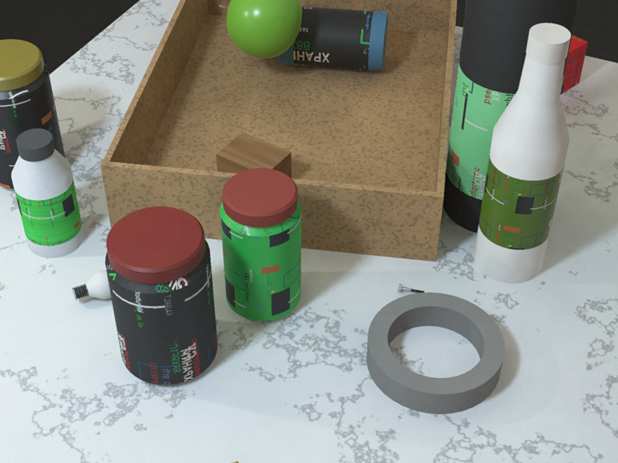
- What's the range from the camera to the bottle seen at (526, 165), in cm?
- The camera sees the bottle seen at (526, 165) at a depth of 79.8 cm.
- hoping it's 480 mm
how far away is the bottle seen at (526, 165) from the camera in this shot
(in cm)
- The camera is separated from the bottle seen at (526, 165) by 79.8 cm.
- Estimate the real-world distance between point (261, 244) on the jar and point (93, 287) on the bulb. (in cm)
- In the real scene, point (261, 244) on the jar and point (93, 287) on the bulb are separated by 16.5 cm, point to point.
